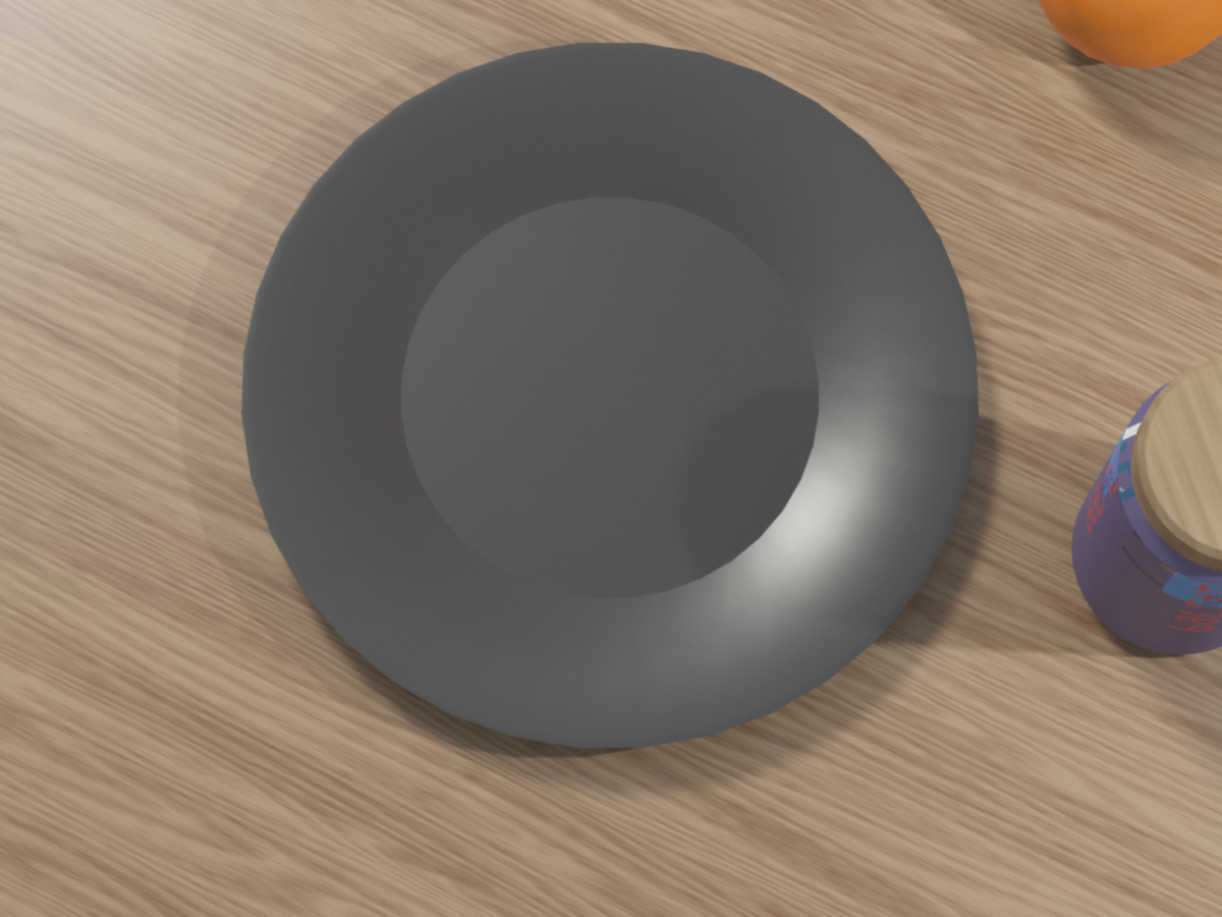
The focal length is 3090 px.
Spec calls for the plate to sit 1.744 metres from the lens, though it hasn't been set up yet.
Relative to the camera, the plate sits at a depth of 0.975 metres.
